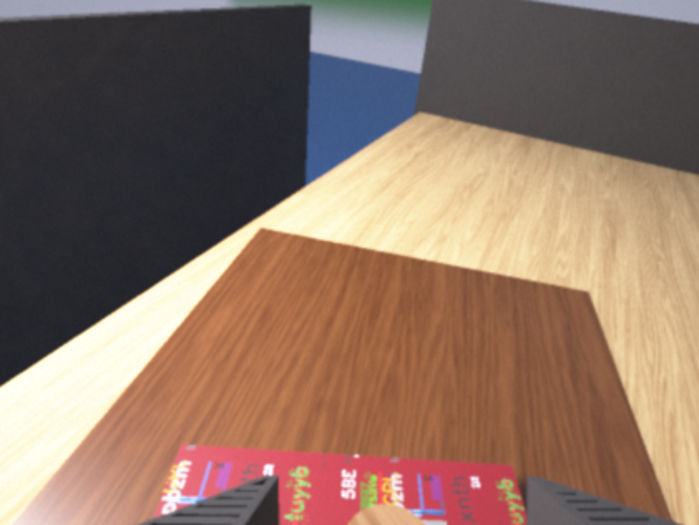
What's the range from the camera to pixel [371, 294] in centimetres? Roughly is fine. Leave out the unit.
39
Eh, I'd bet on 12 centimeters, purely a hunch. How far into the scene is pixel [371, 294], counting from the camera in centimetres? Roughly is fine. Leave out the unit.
39
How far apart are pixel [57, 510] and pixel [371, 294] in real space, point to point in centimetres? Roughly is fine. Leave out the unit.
25
